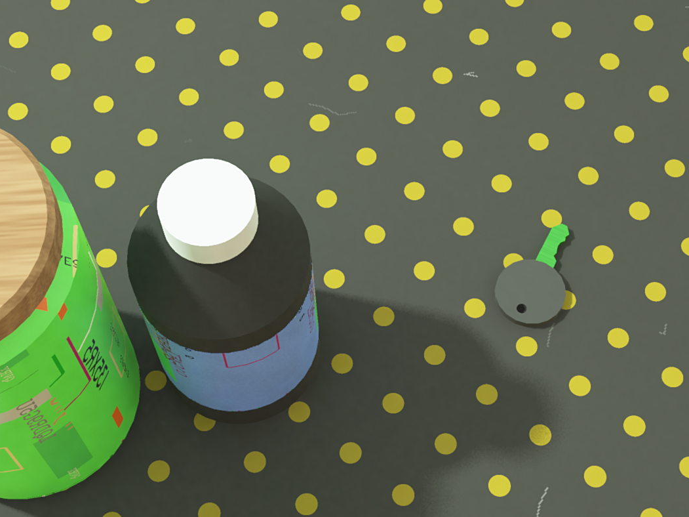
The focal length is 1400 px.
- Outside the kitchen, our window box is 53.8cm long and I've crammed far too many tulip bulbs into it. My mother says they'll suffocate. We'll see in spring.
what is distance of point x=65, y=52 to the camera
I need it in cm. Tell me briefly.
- Looks like 60.4 cm.
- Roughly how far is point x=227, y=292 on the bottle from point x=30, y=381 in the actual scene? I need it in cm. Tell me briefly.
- Roughly 6.6 cm.
